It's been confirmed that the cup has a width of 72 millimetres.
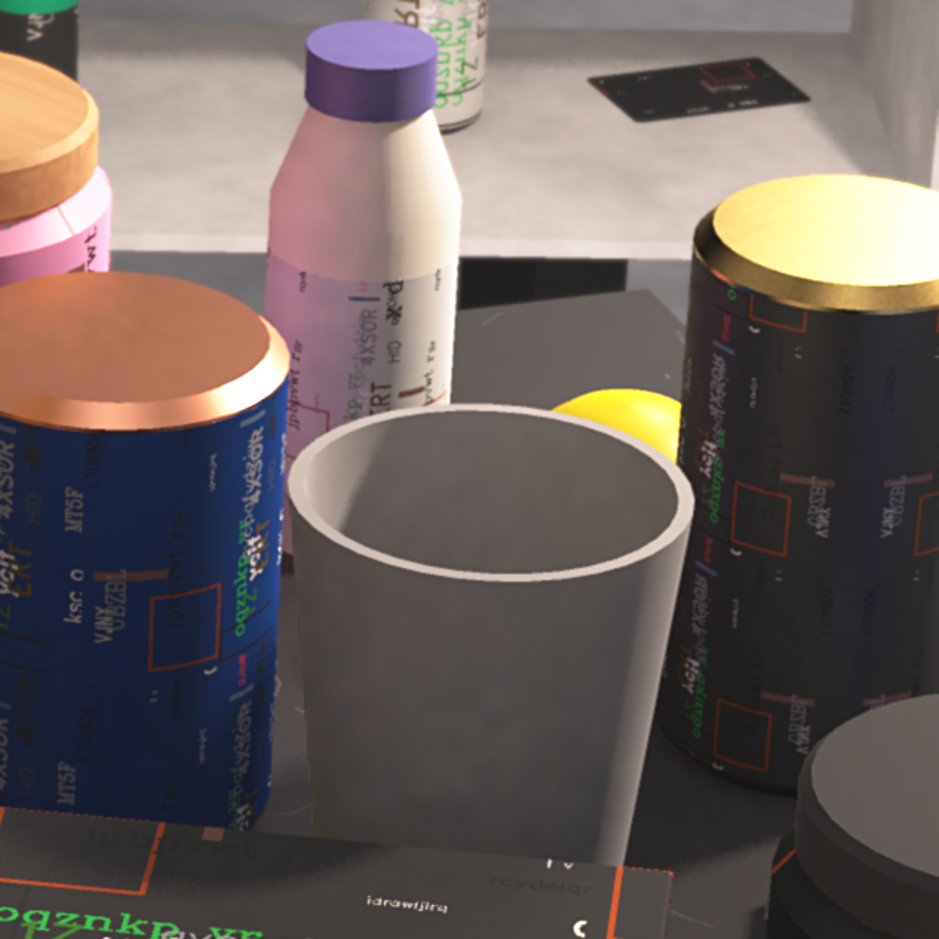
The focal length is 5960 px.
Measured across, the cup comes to 72 millimetres.
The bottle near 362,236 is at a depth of 1347 millimetres.
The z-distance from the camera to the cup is 1139 millimetres.
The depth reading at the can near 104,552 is 1214 millimetres.
